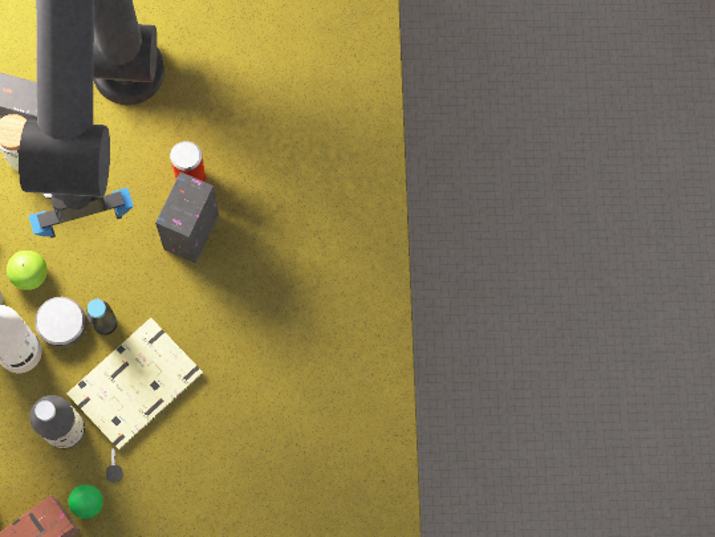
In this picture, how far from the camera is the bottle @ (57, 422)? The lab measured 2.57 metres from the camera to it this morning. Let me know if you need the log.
I'll go with the given 2.57 metres.
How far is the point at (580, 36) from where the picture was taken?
It's 4.09 metres away.
